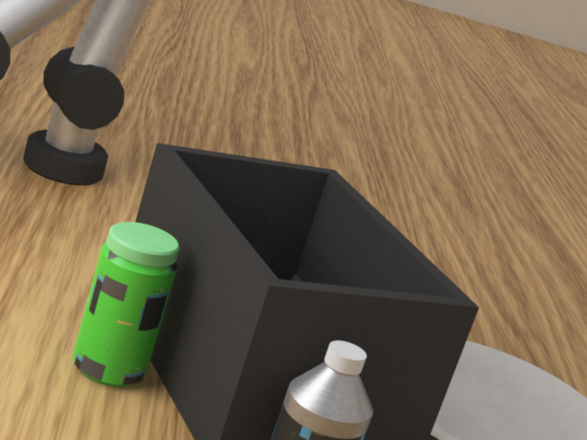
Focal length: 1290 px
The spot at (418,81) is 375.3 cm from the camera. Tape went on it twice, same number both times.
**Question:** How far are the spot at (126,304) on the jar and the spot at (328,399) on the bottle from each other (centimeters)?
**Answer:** 29.6 cm.

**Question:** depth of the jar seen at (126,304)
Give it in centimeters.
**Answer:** 151.6 cm.

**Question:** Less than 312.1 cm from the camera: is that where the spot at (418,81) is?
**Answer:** No.

